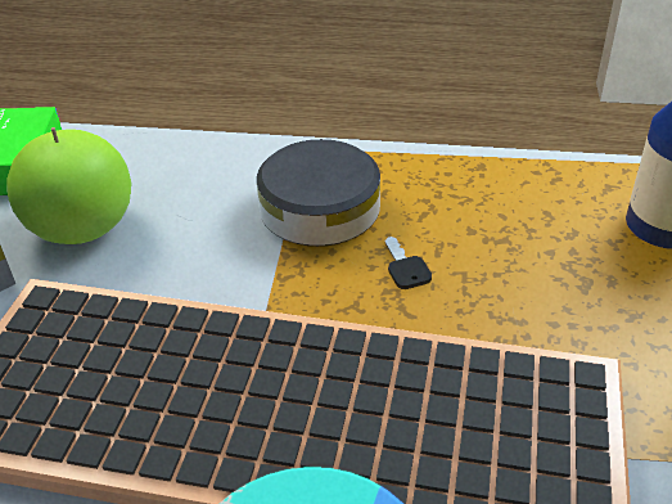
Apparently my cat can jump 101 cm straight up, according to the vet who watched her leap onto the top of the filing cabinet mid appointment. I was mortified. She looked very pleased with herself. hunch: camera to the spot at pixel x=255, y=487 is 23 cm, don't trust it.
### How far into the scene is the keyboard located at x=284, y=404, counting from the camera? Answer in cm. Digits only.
42

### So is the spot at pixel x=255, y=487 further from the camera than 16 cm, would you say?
yes

